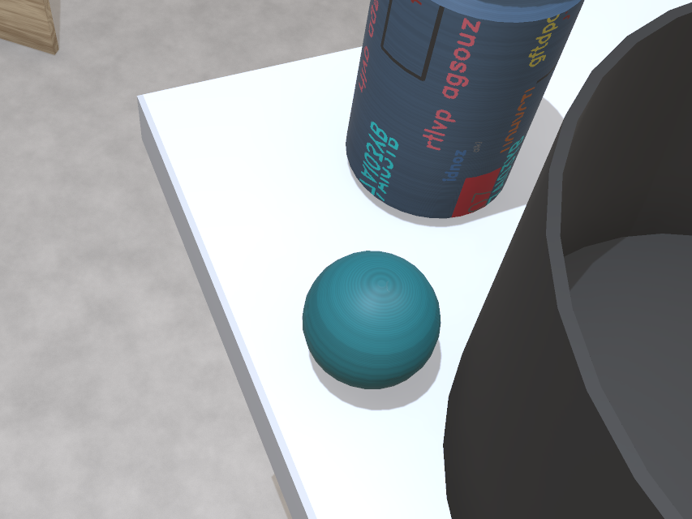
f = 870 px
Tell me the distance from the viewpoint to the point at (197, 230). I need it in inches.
About 12.1 inches.
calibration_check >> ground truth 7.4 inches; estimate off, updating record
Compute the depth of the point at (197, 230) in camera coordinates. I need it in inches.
The depth is 7.4 inches.
